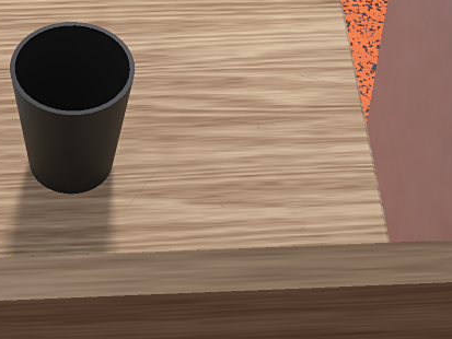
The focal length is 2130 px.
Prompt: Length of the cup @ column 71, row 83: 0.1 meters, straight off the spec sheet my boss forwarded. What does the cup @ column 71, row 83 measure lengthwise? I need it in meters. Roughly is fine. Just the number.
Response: 0.1

